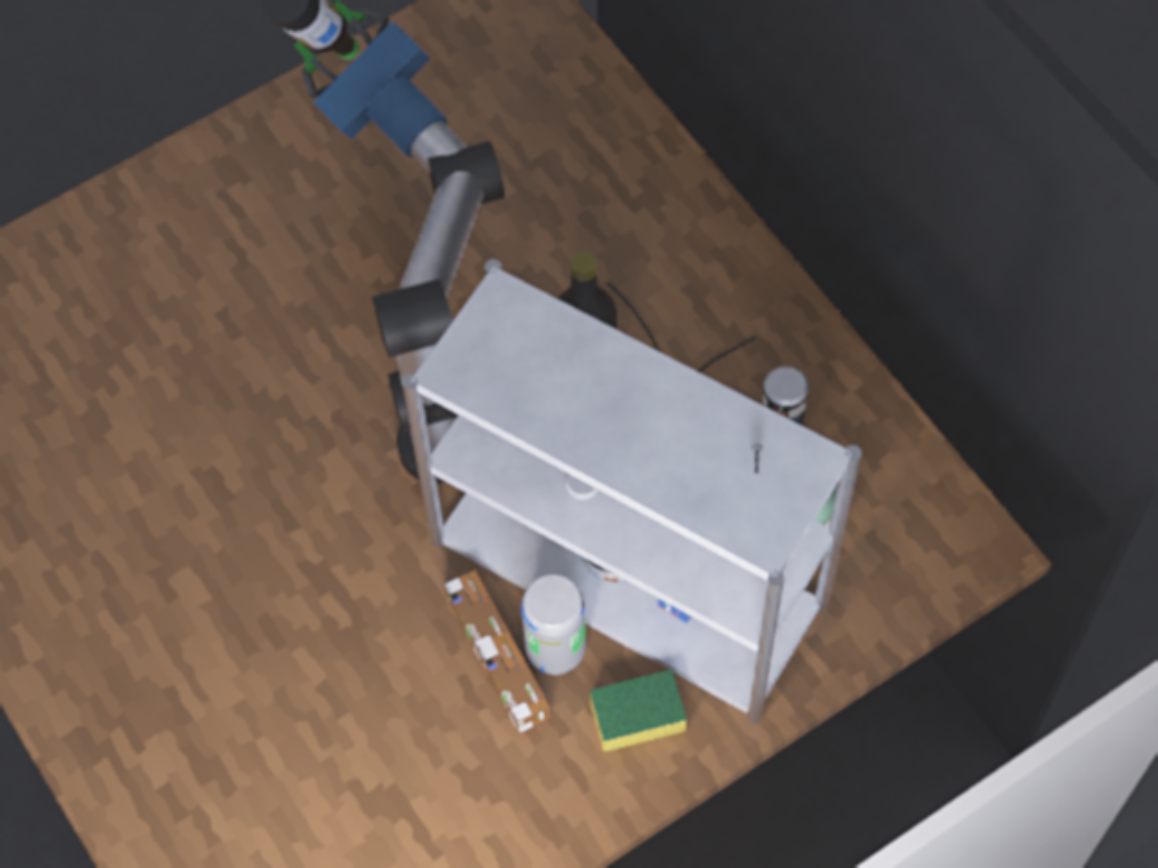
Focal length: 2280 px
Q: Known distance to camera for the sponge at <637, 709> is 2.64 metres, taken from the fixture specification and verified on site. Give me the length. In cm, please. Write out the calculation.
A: Distance from the camera = 264.0 cm (from the question)
Opposite edges: (596, 720), (679, 699)
Apparent size = sqrt((679 - 596)^2 + (720 - 699)^2) = 86 px
Actual size = distance from the camera * apparent size / focal length = 264.0 * 86 / 2280 = 10.0 cm
